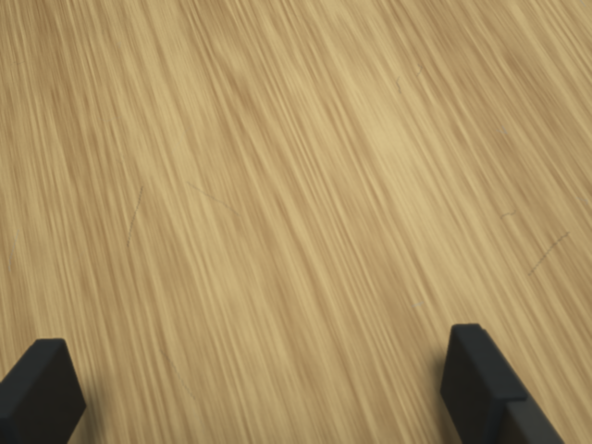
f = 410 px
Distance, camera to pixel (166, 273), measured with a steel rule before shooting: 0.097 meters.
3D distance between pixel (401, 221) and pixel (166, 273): 0.057 meters
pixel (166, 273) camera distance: 0.097 meters
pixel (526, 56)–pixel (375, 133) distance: 0.042 meters
